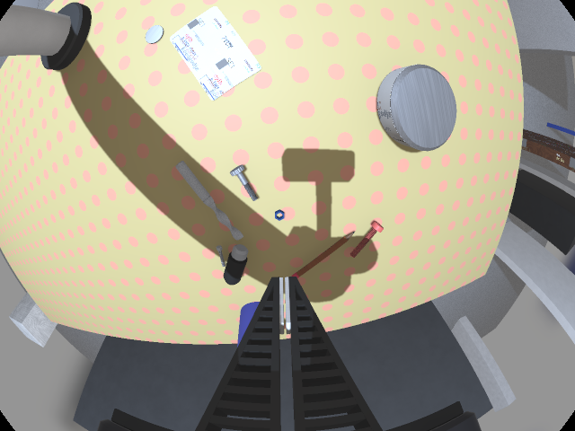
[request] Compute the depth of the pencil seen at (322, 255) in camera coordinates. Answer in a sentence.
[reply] The pencil seen at (322, 255) is at a depth of 25.1 centimeters.
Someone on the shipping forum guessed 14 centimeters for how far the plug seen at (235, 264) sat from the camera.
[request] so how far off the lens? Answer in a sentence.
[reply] The z-distance from the camera to the plug seen at (235, 264) is 22.8 centimeters.
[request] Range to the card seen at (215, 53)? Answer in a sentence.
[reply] The z-distance from the camera to the card seen at (215, 53) is 14.9 centimeters.
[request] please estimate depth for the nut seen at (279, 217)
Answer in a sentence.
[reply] The range from the camera to the nut seen at (279, 217) is 22.8 centimeters.
